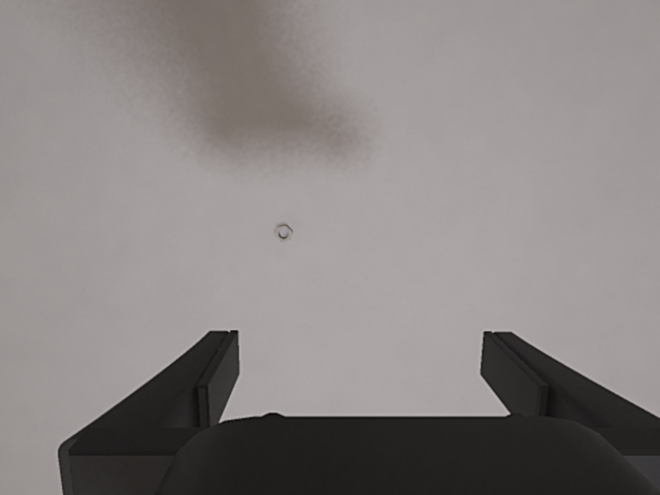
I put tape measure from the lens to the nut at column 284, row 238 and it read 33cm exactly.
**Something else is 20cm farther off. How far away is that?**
53cm.

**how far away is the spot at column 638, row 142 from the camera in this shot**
About 31.4cm.

